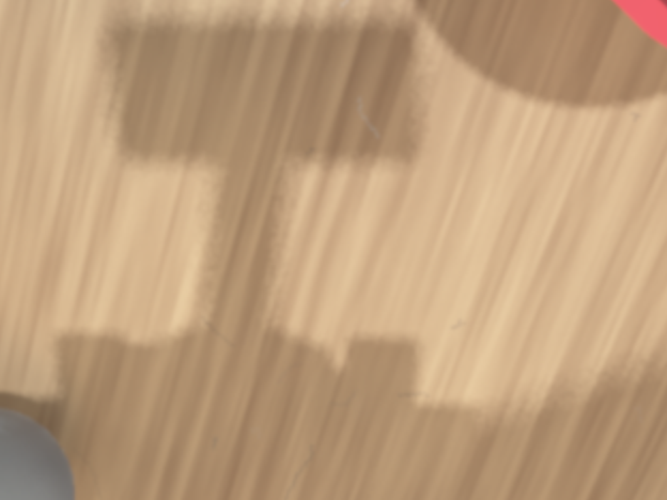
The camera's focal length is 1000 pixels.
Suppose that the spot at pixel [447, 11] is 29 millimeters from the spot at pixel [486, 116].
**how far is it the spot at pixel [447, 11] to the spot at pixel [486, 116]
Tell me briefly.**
29 millimeters

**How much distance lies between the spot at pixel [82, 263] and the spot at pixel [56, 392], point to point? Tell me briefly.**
It comes to 41 millimeters.

